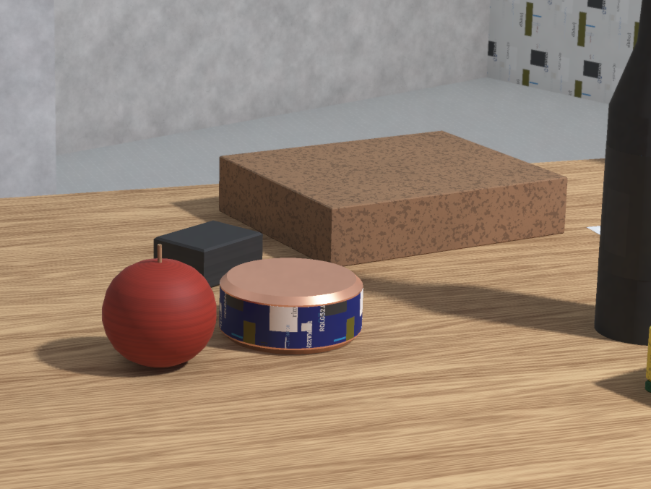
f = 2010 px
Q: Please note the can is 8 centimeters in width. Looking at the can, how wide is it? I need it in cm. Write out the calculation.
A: Actual span: about 8.0 cm (given)
There's nothing to calculate: the width is 8.0 cm.
